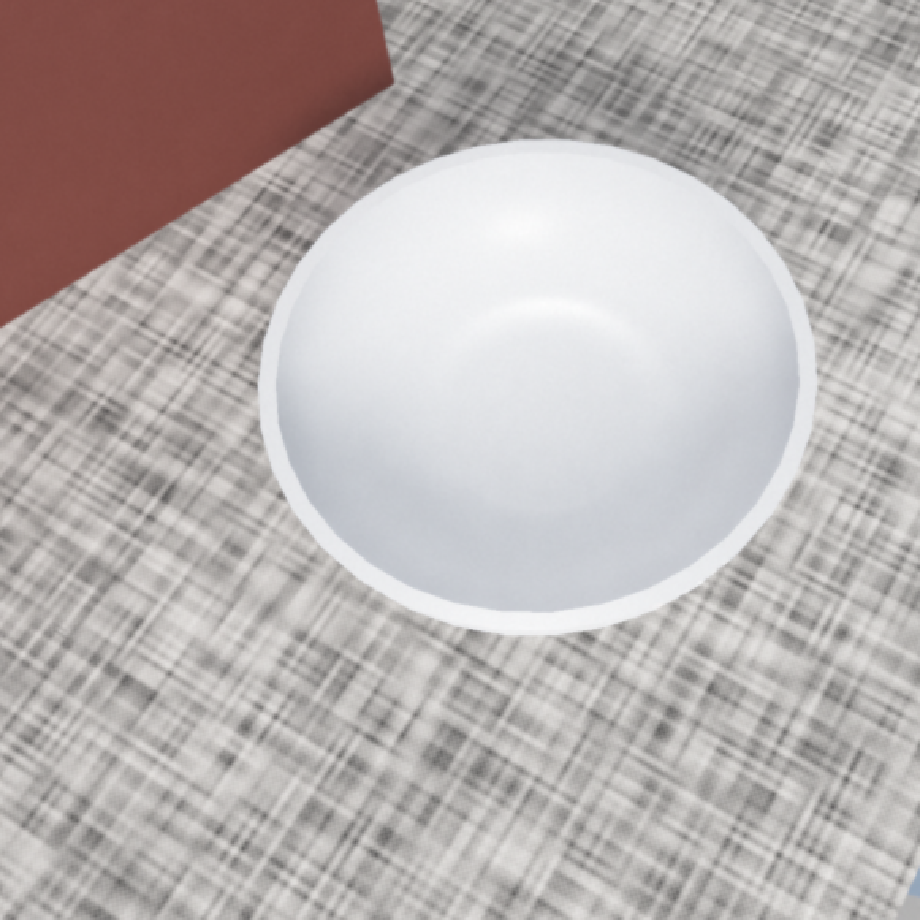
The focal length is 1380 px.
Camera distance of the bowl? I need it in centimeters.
26.3

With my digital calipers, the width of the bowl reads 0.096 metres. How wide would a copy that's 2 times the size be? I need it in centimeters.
19.2

